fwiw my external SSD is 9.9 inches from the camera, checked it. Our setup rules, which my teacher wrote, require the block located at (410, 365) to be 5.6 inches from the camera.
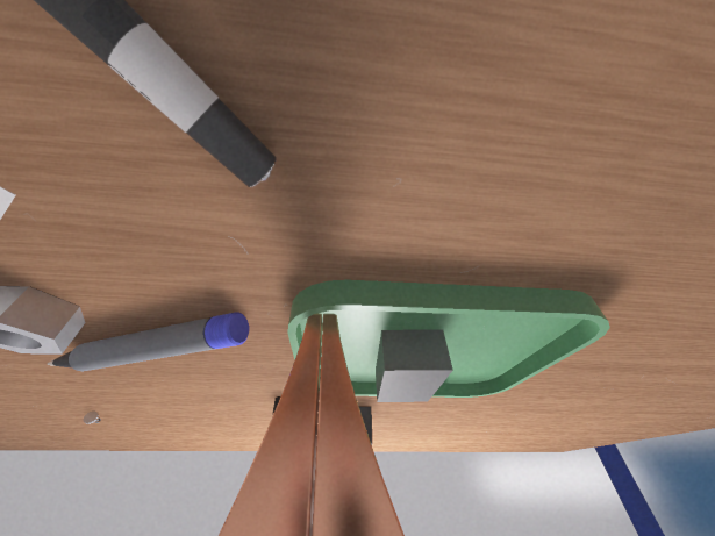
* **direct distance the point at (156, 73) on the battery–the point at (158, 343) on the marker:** 4.9 inches
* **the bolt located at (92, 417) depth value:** 11.1 inches
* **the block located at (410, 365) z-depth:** 5 inches
